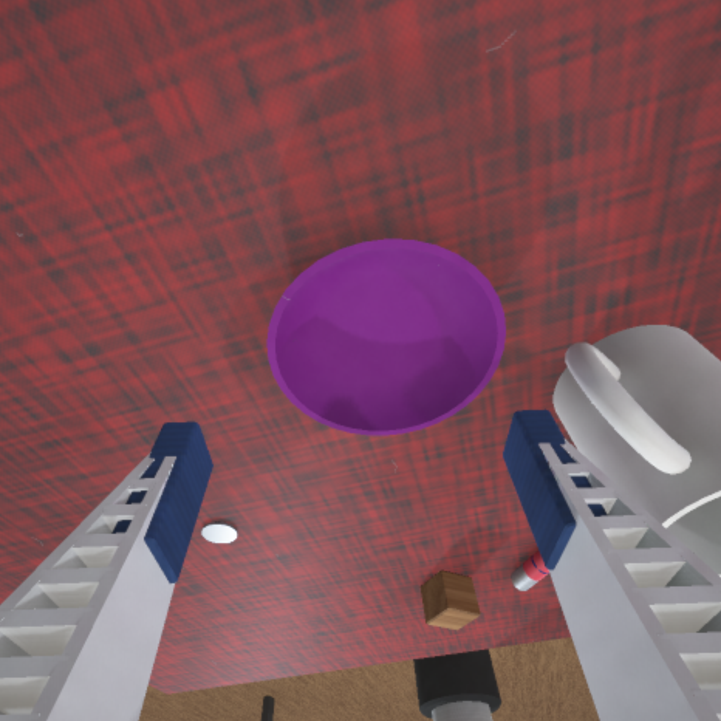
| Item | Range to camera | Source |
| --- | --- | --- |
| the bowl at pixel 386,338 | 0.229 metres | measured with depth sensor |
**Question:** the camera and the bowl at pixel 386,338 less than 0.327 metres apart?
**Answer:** Yes.

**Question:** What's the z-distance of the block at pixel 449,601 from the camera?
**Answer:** The camera is 0.371 metres from the block at pixel 449,601.

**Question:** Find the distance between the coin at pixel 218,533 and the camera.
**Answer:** It's 0.338 metres away.

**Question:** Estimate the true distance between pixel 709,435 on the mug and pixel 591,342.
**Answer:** It comes to 0.078 metres.

